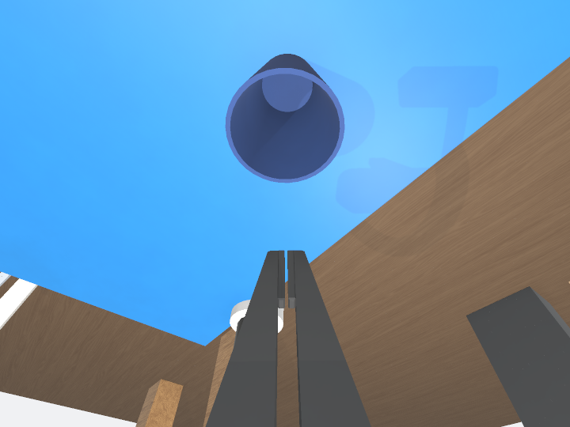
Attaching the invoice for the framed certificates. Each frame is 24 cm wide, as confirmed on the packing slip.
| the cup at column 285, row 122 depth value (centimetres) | 26 |
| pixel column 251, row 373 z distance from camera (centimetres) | 7 |
